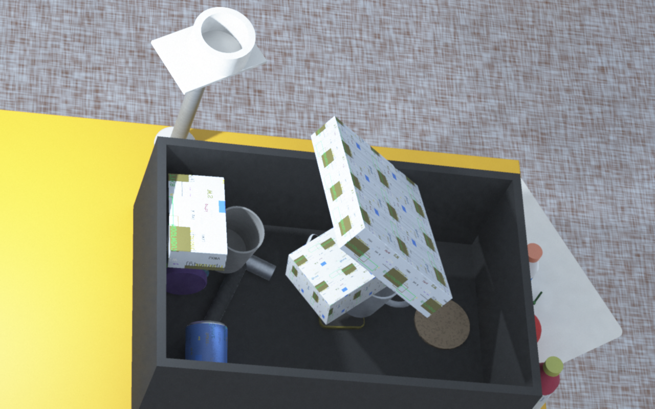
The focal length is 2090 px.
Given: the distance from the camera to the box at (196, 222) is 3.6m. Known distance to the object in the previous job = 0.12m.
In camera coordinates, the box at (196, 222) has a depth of 3.6m.
